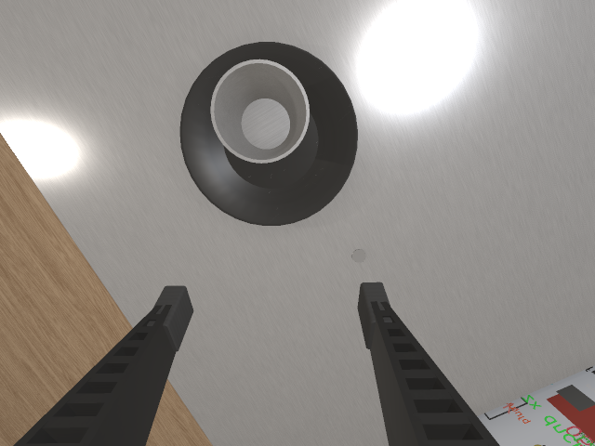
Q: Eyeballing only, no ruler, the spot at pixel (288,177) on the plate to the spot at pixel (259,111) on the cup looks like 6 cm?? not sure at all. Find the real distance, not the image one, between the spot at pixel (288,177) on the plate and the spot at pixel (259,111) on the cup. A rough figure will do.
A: ~8 cm
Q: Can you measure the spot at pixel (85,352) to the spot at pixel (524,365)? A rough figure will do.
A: 169 cm or so.
